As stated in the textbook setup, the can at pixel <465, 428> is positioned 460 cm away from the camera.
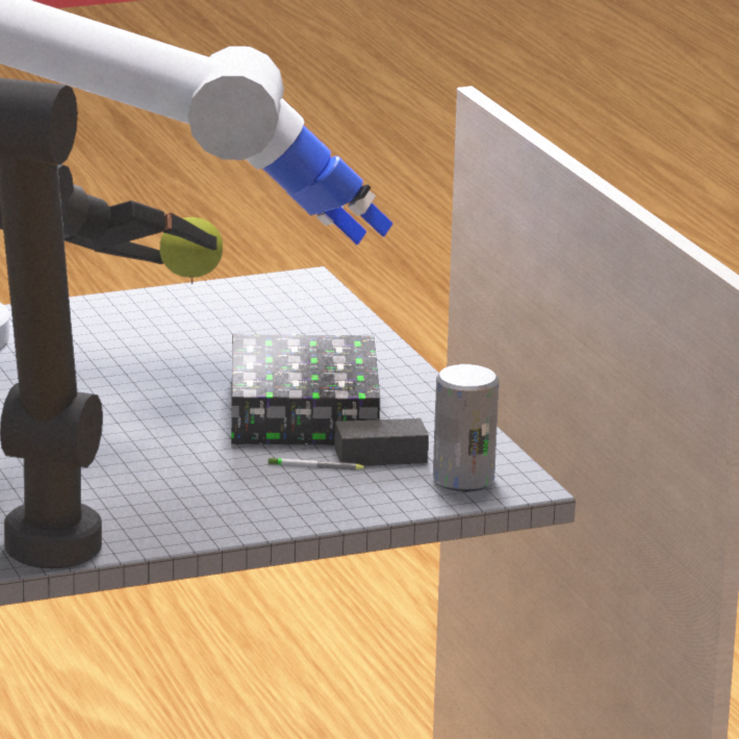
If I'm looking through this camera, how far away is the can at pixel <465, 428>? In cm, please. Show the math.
Depth = 460.0 cm, as given
Answer: 460.0 cm
